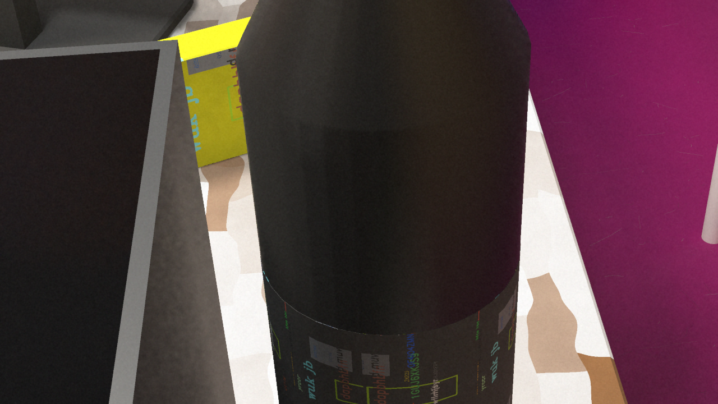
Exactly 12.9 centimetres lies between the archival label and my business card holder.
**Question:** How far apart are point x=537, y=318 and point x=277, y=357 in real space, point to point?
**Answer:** 21.3 centimetres

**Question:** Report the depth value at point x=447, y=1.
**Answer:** 31.7 centimetres

